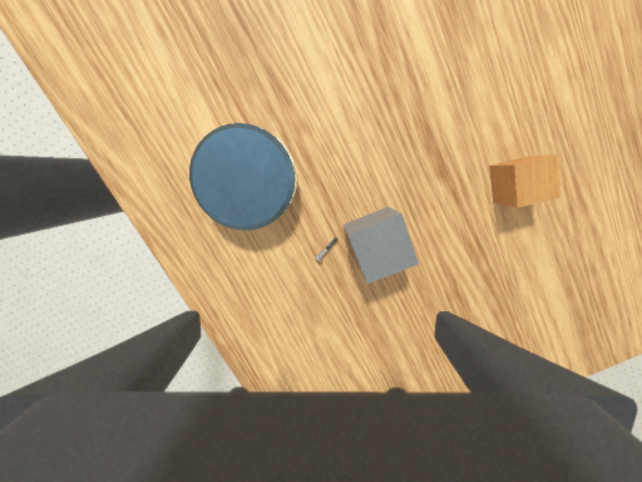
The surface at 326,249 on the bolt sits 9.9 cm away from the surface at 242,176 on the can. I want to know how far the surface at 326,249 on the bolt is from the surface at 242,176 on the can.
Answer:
9.9 cm.
